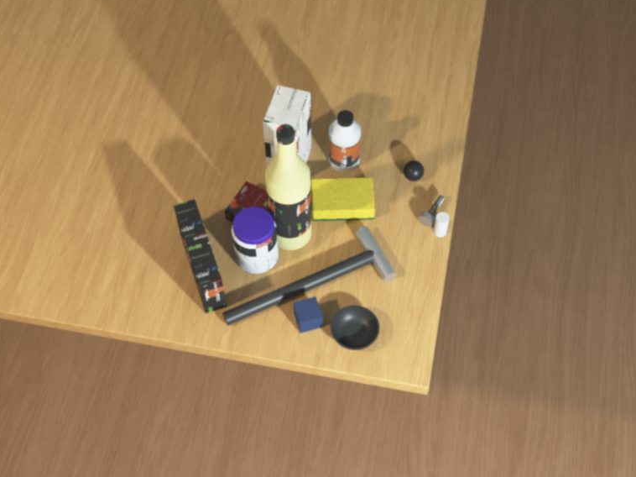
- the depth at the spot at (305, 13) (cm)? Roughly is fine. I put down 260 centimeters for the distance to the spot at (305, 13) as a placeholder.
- 214 centimeters
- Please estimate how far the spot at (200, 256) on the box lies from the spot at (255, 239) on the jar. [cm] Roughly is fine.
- 10 centimeters
